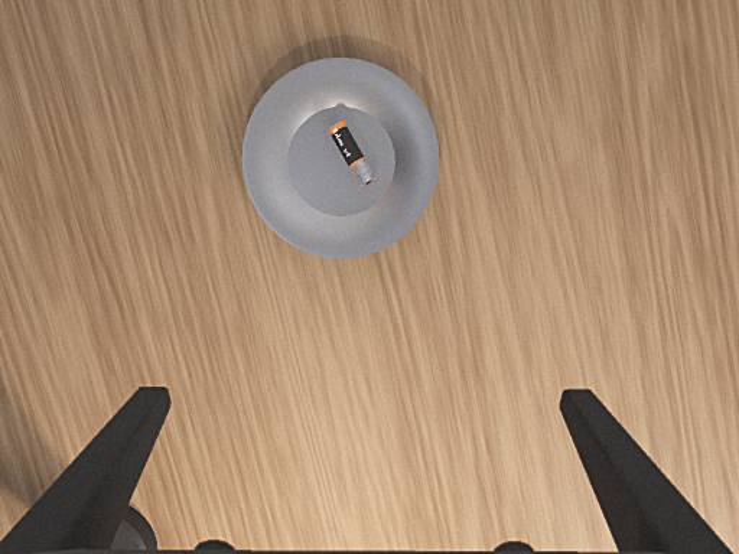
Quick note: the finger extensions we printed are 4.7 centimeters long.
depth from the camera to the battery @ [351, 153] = 36.5 centimeters
